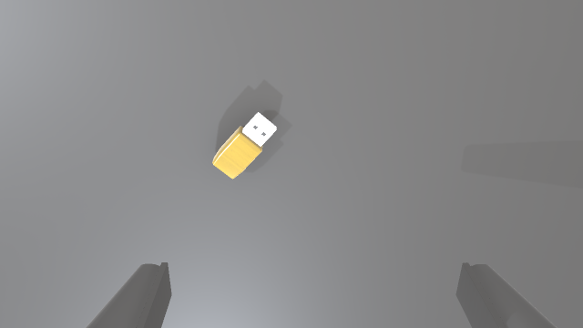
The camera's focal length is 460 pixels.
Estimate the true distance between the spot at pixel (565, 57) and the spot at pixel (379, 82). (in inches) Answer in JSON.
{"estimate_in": 3.5}

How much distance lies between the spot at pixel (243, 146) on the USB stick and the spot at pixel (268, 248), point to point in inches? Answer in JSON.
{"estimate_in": 2.8}

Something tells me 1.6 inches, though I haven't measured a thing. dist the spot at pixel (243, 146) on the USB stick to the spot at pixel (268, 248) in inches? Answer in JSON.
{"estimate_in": 2.8}

